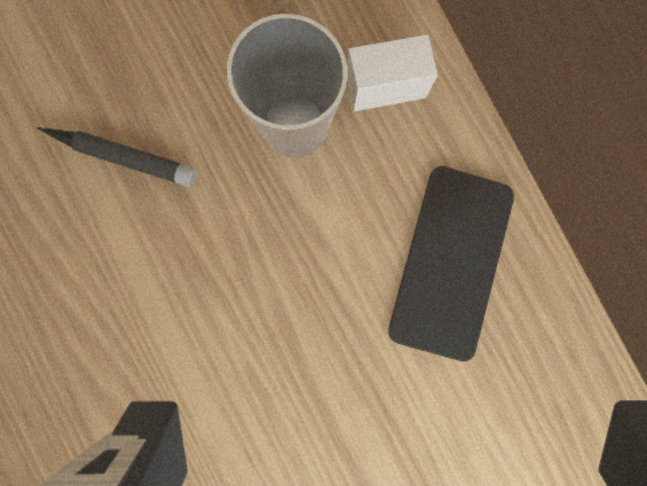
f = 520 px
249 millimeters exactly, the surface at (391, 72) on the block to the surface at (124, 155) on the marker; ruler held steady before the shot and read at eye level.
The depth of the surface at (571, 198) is 1475 millimeters.
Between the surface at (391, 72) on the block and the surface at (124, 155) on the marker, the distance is 249 millimeters.
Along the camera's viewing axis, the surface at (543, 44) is 1529 millimeters out.
